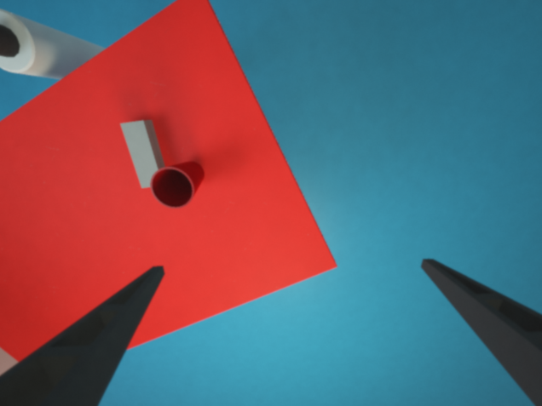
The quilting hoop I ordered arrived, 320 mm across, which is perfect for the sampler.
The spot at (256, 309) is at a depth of 1706 mm.
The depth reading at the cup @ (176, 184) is 459 mm.
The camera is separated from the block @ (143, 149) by 436 mm.
